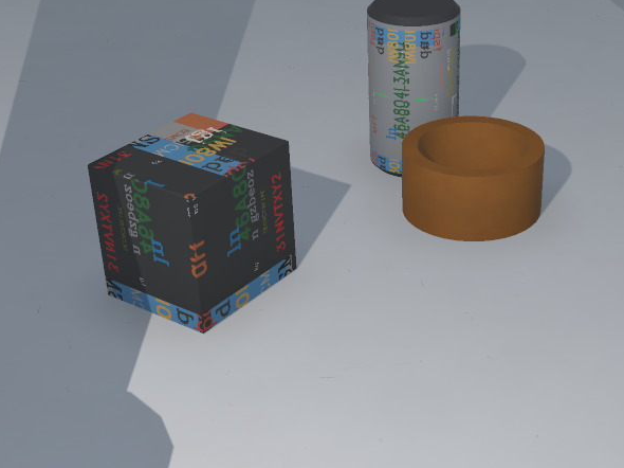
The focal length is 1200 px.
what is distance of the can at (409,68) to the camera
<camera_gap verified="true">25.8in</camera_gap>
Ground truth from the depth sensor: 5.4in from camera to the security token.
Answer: 25.8in
